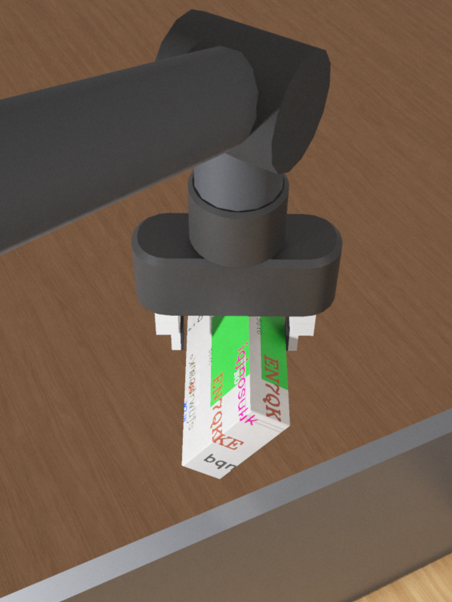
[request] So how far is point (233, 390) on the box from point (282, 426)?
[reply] approx. 4.7 centimeters
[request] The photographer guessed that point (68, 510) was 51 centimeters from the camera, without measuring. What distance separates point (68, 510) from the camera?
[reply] approx. 202.2 centimeters
